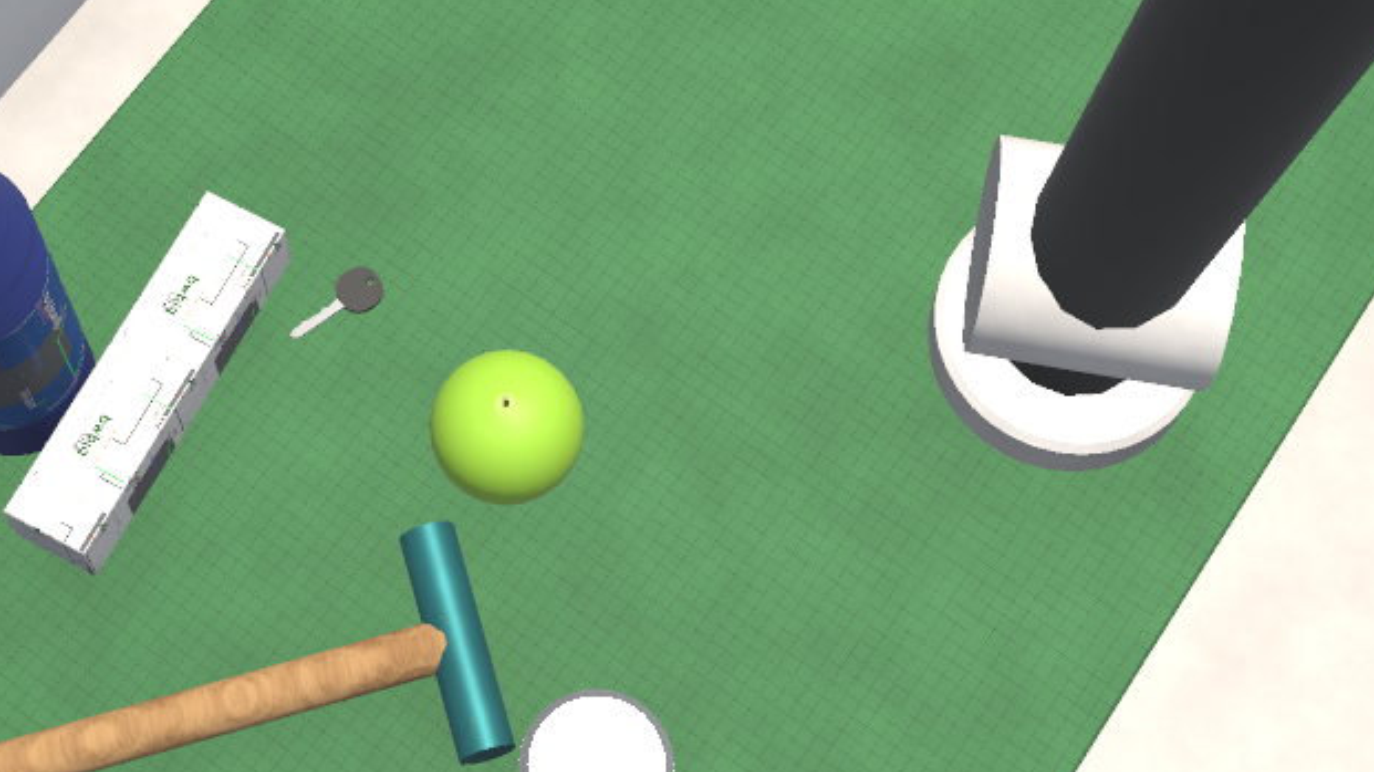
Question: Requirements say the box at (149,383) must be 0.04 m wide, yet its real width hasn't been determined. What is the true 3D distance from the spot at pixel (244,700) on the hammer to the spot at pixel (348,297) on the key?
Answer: Around 0.21 m, point to point.

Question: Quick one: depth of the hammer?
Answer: 1.31 m from the camera.

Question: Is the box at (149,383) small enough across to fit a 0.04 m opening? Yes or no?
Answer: No

